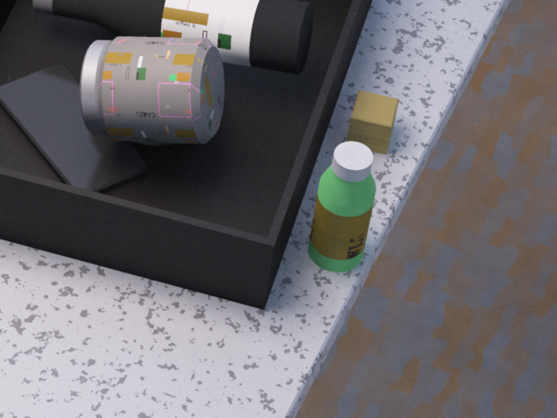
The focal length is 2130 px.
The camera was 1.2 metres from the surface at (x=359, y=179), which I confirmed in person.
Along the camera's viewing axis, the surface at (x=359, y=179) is 1.2 metres out.
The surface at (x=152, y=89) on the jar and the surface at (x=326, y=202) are 0.12 metres apart.
